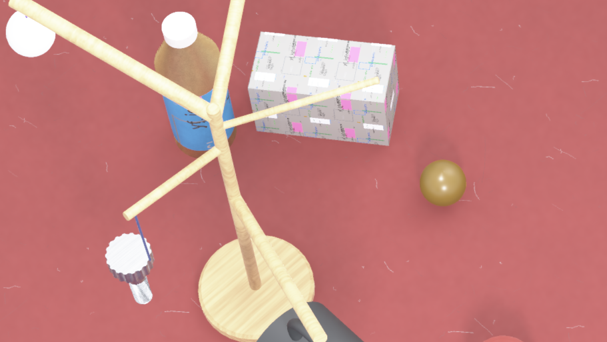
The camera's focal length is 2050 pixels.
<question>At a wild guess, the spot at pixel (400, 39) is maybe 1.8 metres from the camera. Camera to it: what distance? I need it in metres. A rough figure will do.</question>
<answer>The depth at the spot at pixel (400, 39) is 2 metres.</answer>
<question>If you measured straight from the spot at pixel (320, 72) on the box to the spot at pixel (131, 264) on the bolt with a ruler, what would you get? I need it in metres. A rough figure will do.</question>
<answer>Between the spot at pixel (320, 72) on the box and the spot at pixel (131, 264) on the bolt, the distance is 0.3 metres.</answer>
